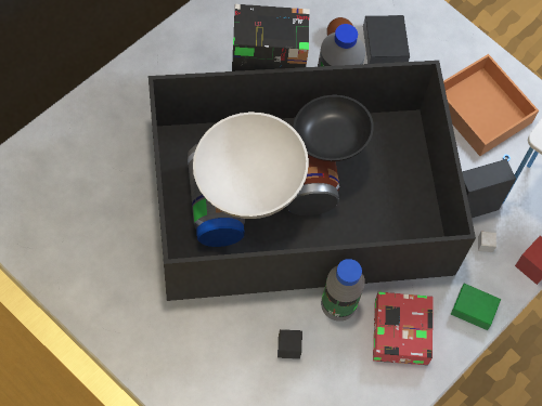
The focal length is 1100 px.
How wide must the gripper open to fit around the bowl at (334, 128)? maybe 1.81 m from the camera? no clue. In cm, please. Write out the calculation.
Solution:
Distance ≈ 143.0 cm
Edges: (305, 144), (366, 109)
Size in the image = sqrt((366 - 305)^2 + (144 - 109)^2) = 70 px
Real size = distance * size in the image / focal length = 143.0 * 70 / 1100 = 9.1 cm
